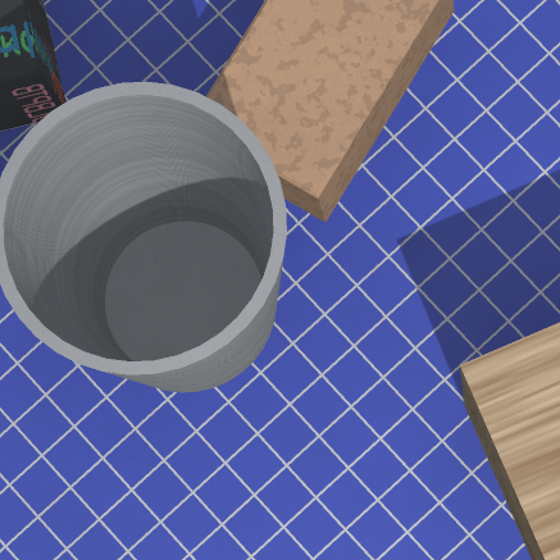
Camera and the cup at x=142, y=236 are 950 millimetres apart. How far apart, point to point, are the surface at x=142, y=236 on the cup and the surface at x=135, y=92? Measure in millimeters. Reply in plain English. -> The 3D distance between the surface at x=142, y=236 on the cup and the surface at x=135, y=92 comes to 120 millimetres.
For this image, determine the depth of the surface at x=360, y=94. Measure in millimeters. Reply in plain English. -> The distance from the camera to the surface at x=360, y=94 is 917 millimetres.
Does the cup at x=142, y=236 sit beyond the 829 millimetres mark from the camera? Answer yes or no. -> yes
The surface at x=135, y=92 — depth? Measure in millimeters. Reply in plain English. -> The surface at x=135, y=92 is at a depth of 836 millimetres.
